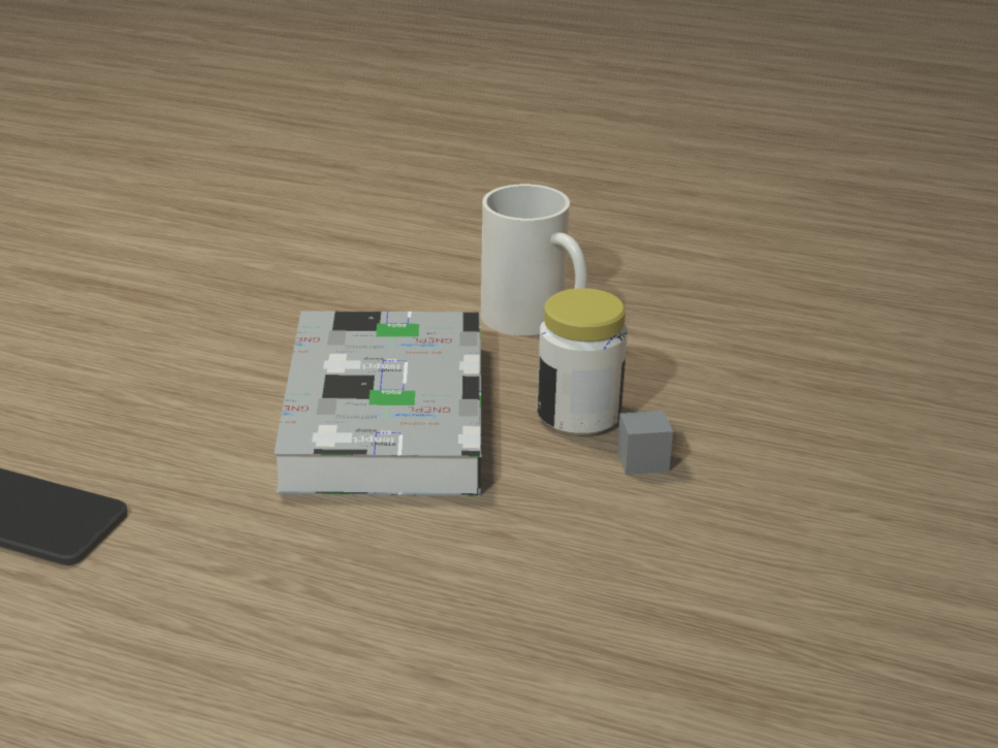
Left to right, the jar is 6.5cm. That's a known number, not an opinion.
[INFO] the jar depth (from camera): 120.3cm
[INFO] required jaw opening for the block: 3.8cm
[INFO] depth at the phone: 116.1cm
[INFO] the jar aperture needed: 6.5cm
